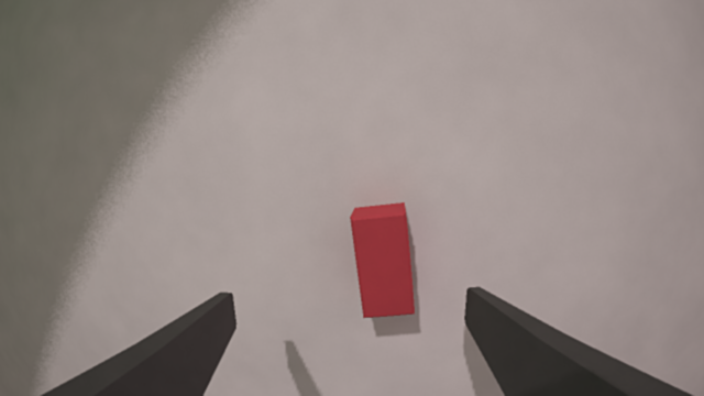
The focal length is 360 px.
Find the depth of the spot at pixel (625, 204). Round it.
roughly 16 cm
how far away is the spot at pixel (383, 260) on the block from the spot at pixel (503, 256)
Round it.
roughly 7 cm
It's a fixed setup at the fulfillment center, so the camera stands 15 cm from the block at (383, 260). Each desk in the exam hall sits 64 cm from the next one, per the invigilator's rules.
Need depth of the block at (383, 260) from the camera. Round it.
15 cm
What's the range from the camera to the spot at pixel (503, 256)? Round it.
roughly 17 cm
